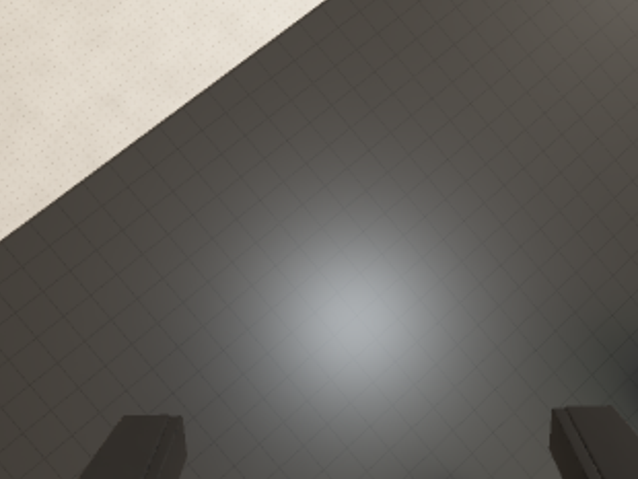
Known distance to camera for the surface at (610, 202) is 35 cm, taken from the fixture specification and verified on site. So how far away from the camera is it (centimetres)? 35 cm
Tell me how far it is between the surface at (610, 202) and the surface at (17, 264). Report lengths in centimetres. 29.8 cm
